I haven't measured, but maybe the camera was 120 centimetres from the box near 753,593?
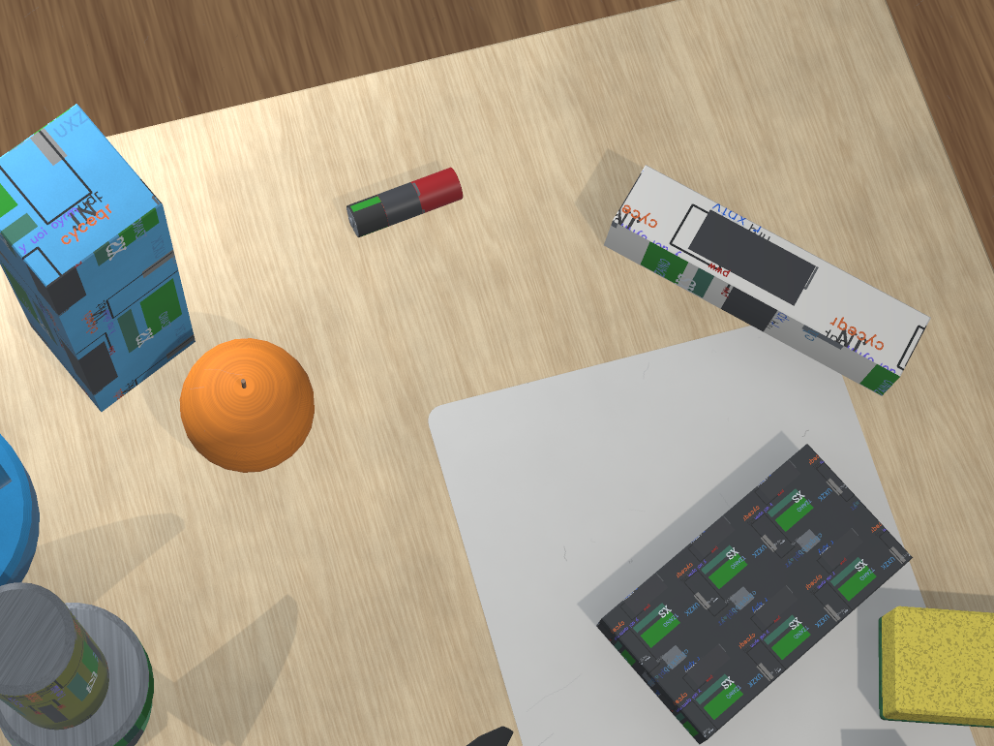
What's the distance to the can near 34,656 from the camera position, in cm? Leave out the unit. 82.1
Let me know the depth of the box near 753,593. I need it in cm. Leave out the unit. 102.7
